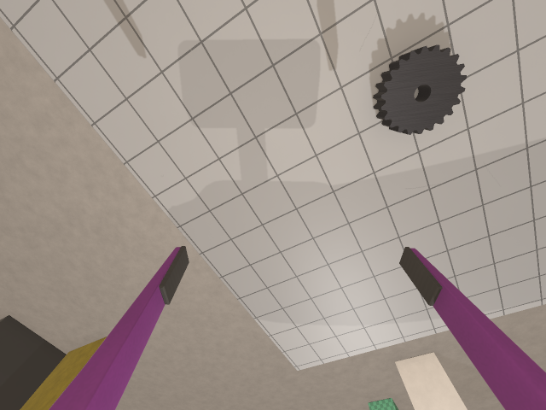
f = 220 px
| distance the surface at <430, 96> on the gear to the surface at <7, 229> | 187.4 centimeters |
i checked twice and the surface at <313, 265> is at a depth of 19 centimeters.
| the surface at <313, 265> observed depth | 19 centimeters |
